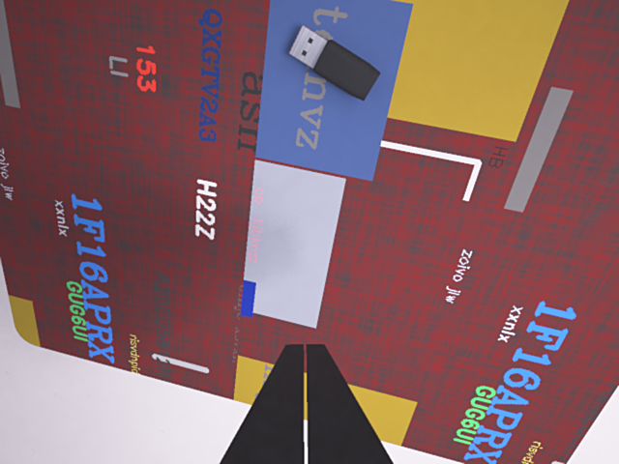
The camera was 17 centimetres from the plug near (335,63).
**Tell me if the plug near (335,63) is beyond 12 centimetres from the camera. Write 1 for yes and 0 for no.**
1

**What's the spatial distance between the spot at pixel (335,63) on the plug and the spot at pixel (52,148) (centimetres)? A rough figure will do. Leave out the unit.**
16

